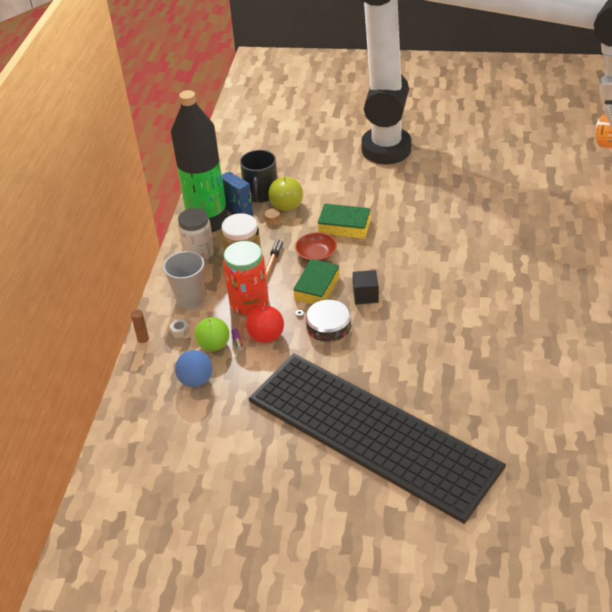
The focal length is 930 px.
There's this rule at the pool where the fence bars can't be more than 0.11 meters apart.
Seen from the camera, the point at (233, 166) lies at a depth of 2.16 meters.
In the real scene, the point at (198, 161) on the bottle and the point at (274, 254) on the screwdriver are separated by 0.24 meters, point to point.
